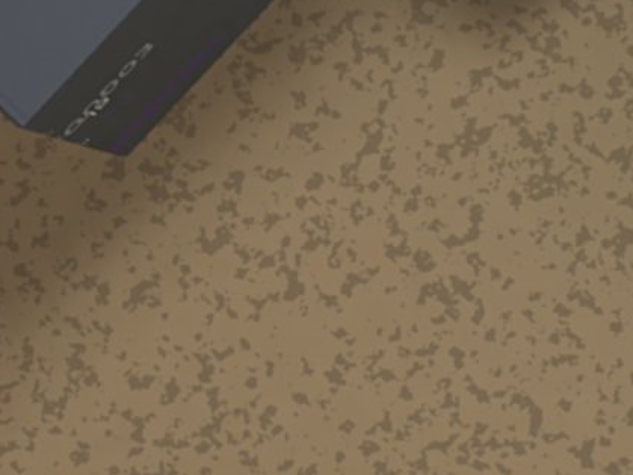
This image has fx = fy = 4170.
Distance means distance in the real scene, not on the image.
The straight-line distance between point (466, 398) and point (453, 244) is 28 millimetres.
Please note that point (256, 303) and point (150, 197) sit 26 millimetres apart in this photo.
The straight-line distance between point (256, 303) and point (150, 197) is 26 millimetres.
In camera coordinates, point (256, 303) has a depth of 709 millimetres.
